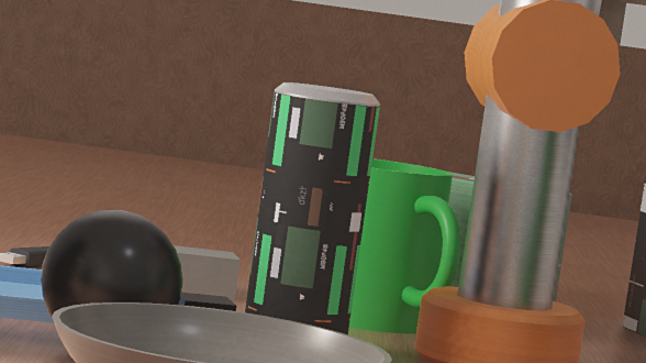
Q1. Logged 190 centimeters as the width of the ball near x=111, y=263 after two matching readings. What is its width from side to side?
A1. That 190 centimeters doesn't fit this picture. I'd estimate 6.3 centimeters.

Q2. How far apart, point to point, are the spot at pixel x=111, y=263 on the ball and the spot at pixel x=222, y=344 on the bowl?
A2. 6.6 centimeters

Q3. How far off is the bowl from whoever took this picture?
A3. 93.9 centimeters

